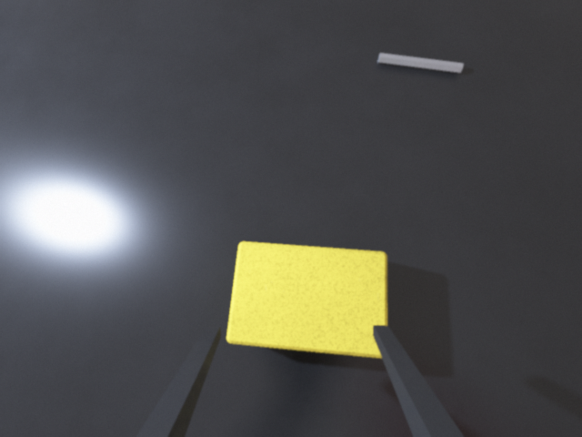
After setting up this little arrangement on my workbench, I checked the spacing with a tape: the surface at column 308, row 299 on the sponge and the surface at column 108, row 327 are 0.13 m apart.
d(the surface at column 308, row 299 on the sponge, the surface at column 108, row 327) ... 0.13 m.
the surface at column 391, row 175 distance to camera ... 0.2 m.
